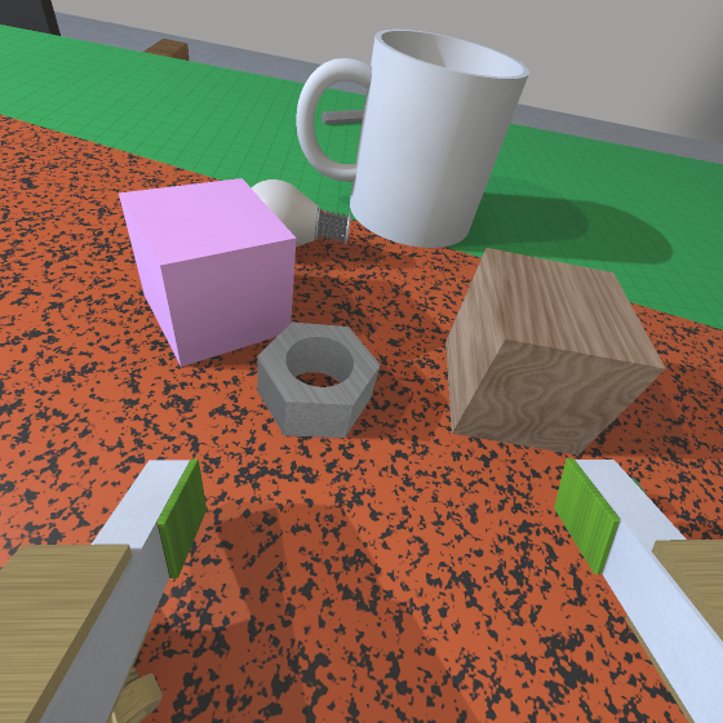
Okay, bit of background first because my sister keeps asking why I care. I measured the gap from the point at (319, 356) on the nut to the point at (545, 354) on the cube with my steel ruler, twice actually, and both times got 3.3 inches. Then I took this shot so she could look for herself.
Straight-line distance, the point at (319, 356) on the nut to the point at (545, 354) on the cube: 3.3 inches.
